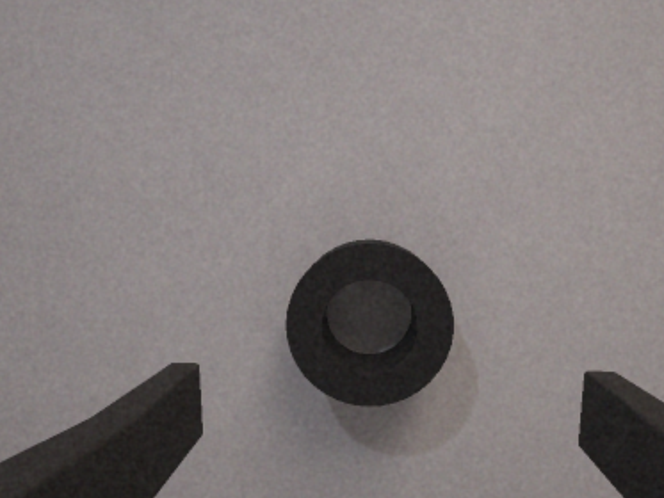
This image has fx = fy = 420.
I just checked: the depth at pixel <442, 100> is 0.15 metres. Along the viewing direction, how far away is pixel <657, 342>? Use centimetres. 15.1
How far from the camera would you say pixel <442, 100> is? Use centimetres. 15
